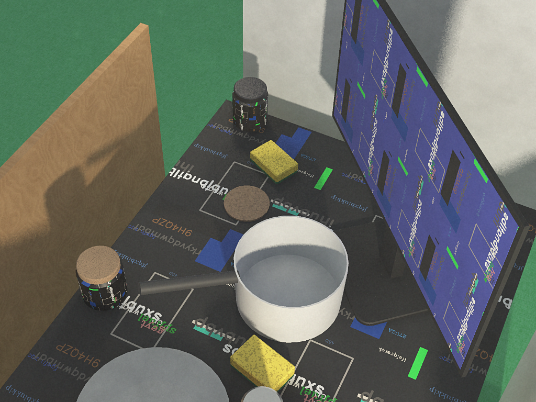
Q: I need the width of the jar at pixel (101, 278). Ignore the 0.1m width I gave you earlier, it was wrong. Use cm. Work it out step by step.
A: Depth ≈ 142.8 cm
Endpoints: (78, 282), (124, 273)
Size in pixels = sqrt((124 - 78)^2 + (282 - 273)^2) = 47 px
Focal length ≈ 810 px
Actual size = depth * size in pixels / focal length = 142.8 * 47 / 810 = 8.3 cm
